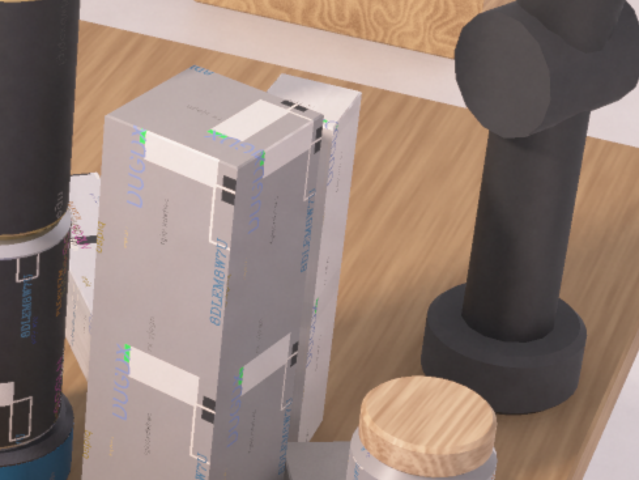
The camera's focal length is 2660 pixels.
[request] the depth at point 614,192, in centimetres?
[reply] about 155.8 cm
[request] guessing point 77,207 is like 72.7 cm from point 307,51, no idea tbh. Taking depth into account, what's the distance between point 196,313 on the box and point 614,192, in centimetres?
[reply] about 47.4 cm
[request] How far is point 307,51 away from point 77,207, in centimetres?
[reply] about 168 cm
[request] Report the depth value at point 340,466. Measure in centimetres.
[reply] about 124.2 cm
